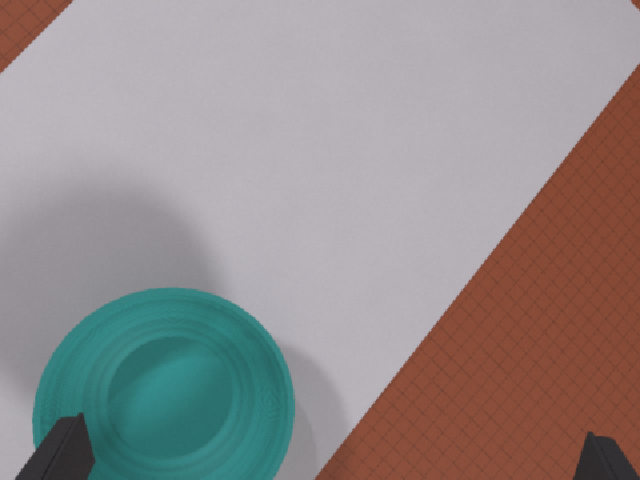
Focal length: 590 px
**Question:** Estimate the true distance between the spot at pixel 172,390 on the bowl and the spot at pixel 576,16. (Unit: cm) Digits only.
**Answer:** 31.2

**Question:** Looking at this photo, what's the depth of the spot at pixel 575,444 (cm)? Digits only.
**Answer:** 34.7

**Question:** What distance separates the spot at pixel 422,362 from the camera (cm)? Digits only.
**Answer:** 32.6

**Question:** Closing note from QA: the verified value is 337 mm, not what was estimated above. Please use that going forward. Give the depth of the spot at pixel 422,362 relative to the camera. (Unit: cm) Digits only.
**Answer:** 33.7

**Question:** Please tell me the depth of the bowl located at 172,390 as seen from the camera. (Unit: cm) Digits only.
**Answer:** 30.1

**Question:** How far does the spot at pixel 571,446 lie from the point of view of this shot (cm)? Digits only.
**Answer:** 35.8

